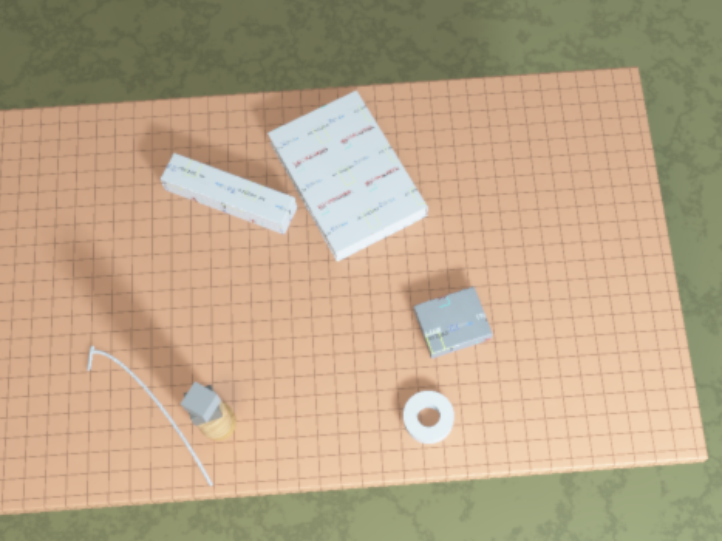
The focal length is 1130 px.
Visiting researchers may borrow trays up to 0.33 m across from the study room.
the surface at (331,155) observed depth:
1.65 m
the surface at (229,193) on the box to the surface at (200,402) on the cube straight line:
0.36 m
